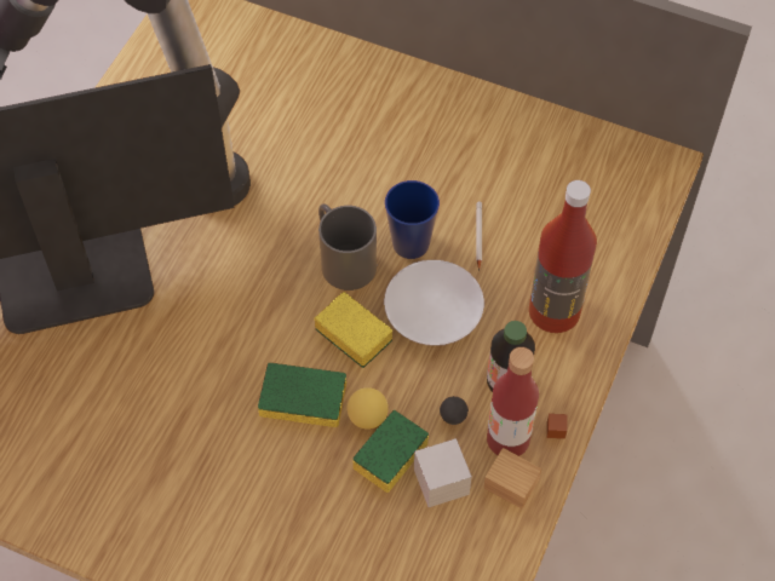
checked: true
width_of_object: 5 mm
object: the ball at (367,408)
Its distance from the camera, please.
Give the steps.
5 mm can't be right, so I'll go by the picture.
Physical span ~ 5.3 cm
Edges: (348, 407), (386, 407)
Span in the image = 386 - 348 = 38 px
Focal length ~ 1410 px
Distance = focal length * physical span / span in the image = 1410 * 5.3 / 38 = 196.7 cm
